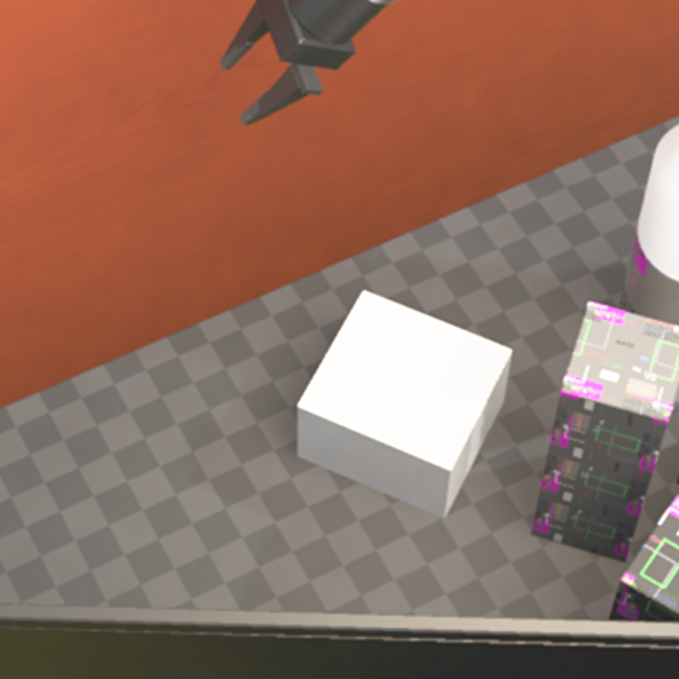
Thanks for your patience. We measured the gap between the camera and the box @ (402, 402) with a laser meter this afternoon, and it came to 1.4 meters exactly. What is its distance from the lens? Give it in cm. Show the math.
Distance from the camera ~ 140.0 cm (from the question)
Answer: 140.0 cm
